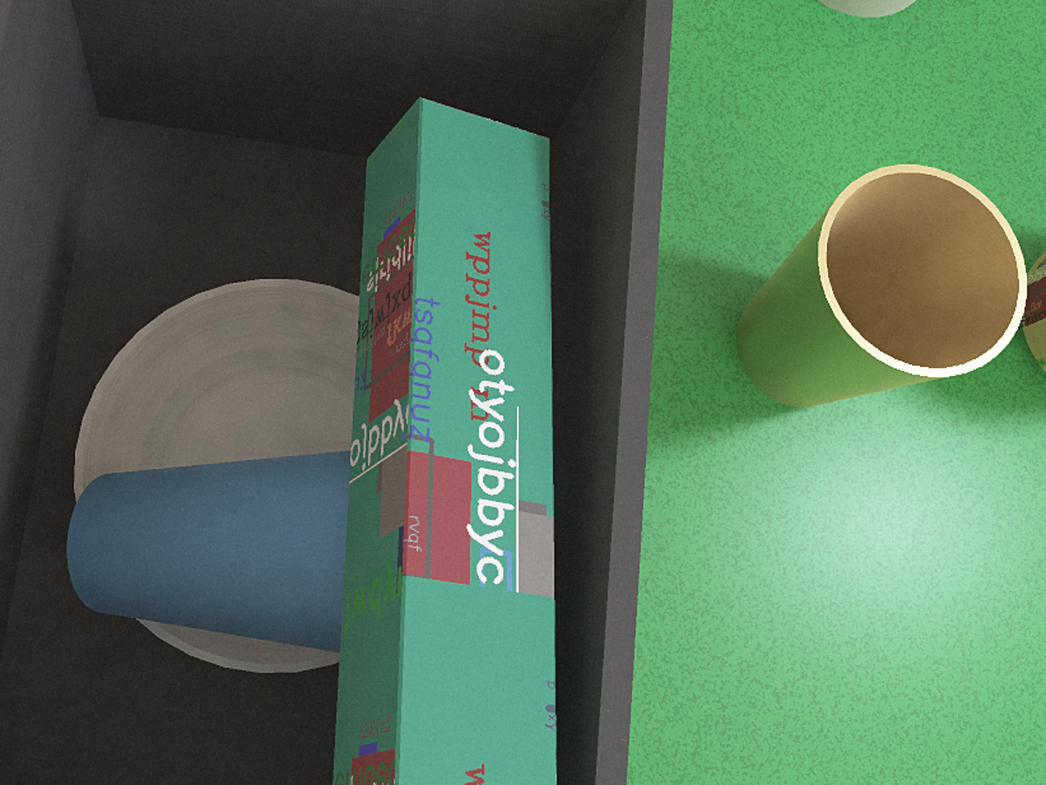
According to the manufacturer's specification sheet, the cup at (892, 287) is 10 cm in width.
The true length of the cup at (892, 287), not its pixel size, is 15 cm.
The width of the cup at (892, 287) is 10 cm.
